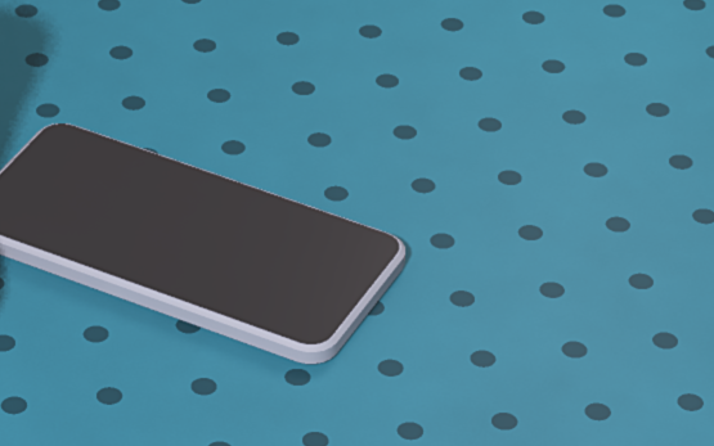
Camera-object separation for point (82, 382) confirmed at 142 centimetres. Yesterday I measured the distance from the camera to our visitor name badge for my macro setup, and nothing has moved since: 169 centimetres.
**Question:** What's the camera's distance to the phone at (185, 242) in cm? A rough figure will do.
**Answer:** 148 centimetres

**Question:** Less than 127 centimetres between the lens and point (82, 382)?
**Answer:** No

